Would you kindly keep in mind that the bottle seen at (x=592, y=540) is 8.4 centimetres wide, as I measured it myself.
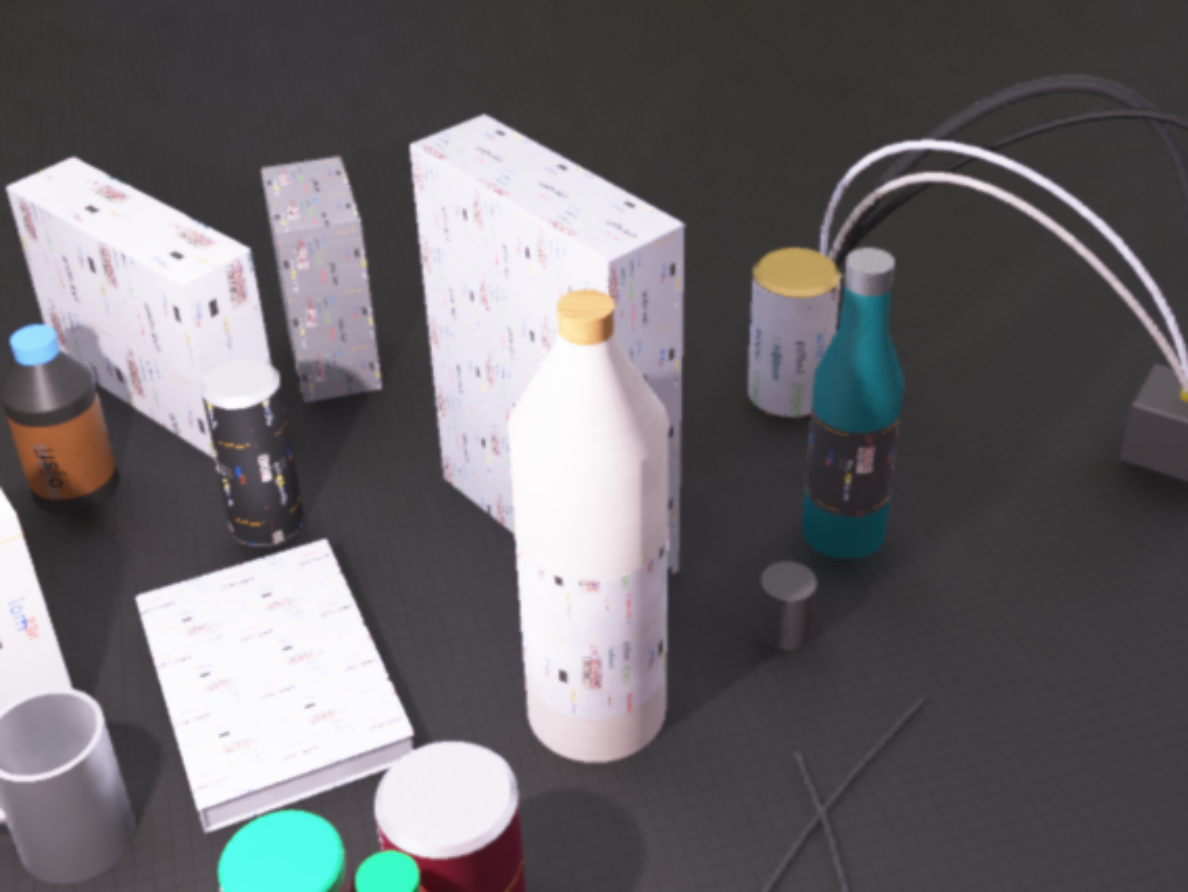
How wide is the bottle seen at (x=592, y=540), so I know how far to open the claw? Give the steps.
Actual size ≈ 8.4 cm, as given
No estimate is needed, so the answer is 8.4 cm.
